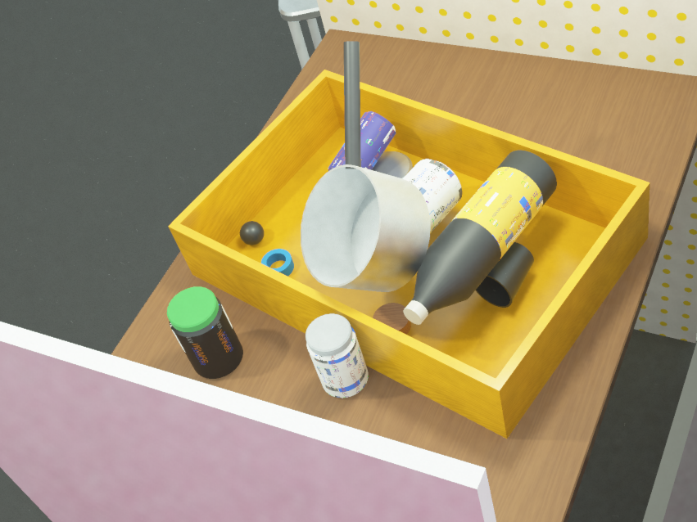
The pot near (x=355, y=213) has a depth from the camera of 1.5 m.
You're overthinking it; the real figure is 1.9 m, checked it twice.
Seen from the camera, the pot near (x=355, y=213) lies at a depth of 1.9 m.
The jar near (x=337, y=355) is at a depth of 1.7 m.
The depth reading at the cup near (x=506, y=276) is 1.8 m.
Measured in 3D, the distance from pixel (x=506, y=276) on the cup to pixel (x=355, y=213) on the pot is 0.3 m.
